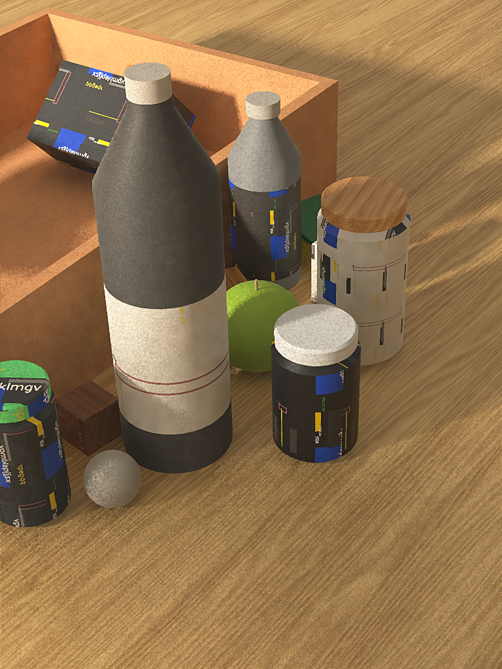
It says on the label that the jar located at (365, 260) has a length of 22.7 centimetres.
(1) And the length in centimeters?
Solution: 22.7 centimetres
